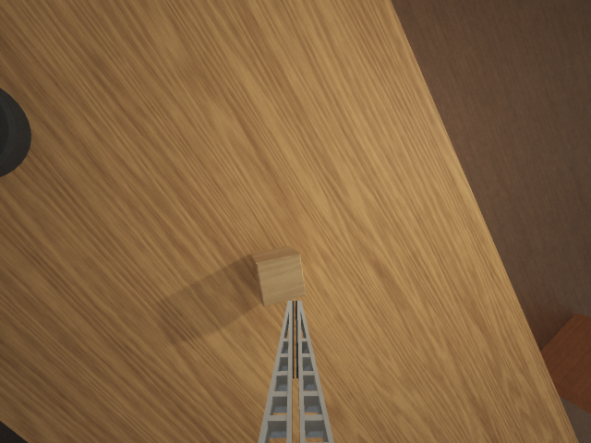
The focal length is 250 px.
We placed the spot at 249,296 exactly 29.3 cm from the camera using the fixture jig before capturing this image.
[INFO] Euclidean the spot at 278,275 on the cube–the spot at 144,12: 28.6 cm
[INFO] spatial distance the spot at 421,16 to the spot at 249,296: 146.3 cm
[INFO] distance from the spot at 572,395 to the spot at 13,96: 237.5 cm
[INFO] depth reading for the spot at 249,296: 29.3 cm
